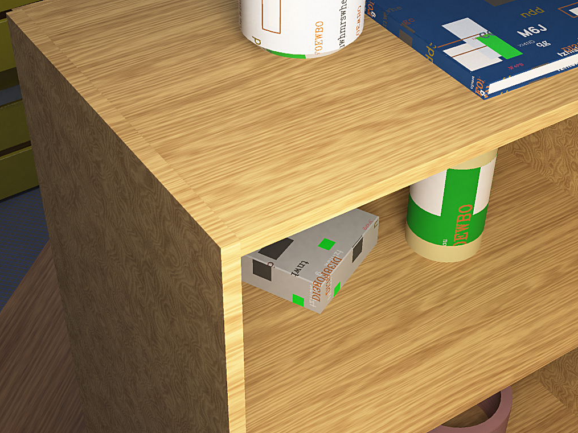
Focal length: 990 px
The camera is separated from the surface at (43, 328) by 118 centimeters.
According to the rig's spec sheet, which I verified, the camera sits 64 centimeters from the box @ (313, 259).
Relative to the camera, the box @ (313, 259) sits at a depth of 64 centimeters.
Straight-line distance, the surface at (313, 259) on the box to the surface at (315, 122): 20 centimeters.
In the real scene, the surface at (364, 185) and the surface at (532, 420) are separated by 47 centimeters, point to point.
